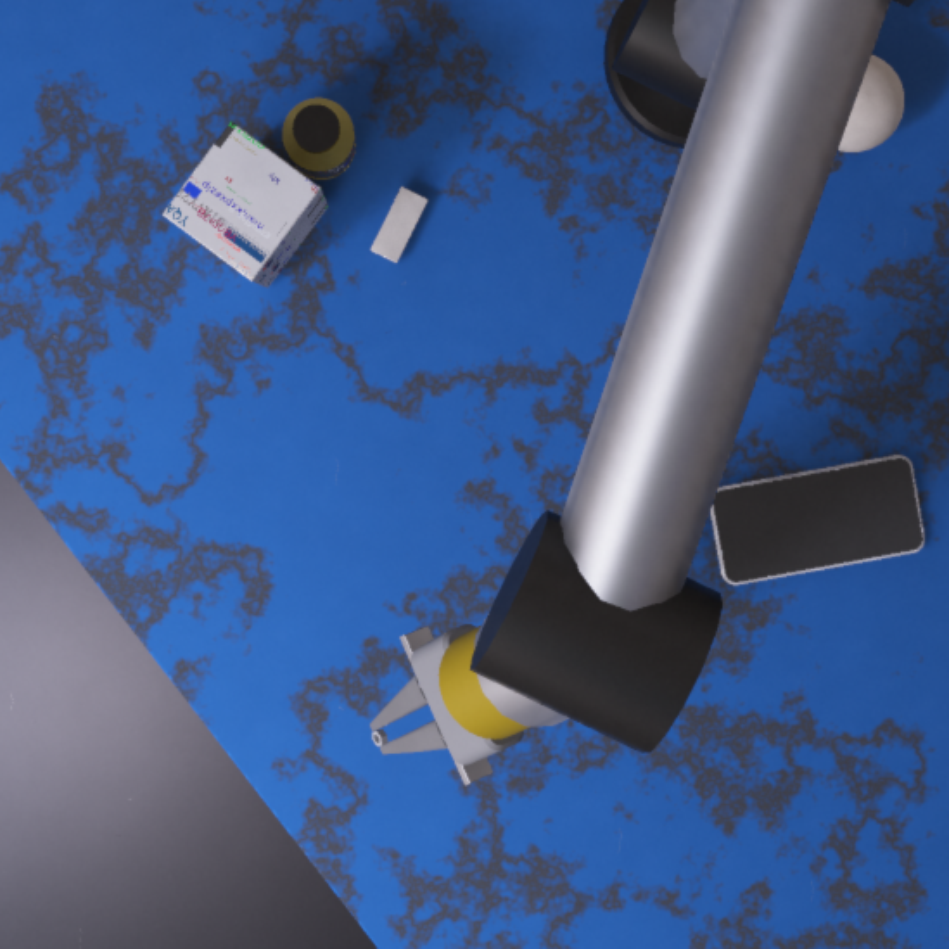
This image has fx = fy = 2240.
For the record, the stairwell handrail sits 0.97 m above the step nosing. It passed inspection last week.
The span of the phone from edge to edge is 0.07 m.
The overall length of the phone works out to 0.14 m.
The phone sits 1.54 m from the camera.
